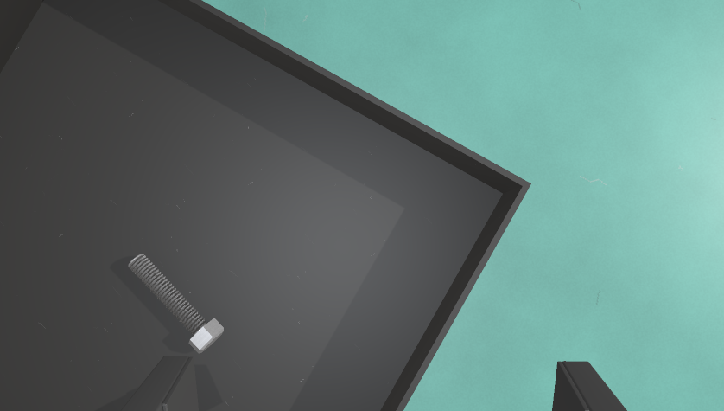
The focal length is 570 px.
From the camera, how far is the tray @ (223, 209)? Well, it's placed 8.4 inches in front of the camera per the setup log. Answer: 8.4 inches
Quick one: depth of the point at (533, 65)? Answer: Approx. 8.4 inches
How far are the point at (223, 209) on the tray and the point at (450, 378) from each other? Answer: Approx. 4.1 inches
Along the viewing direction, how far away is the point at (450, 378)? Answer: Approx. 8.2 inches
